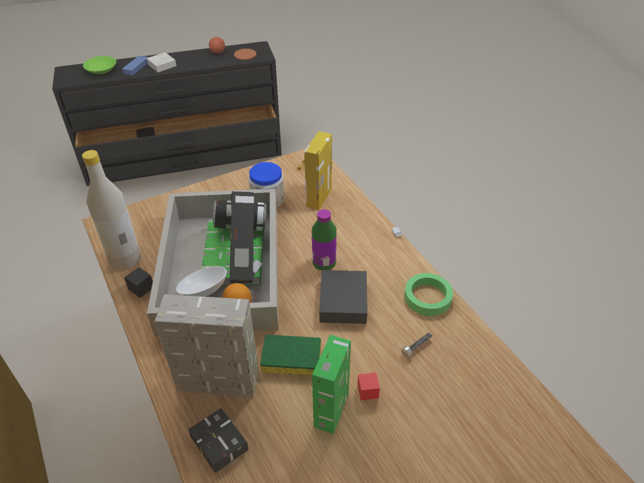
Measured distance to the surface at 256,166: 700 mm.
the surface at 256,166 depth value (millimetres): 700
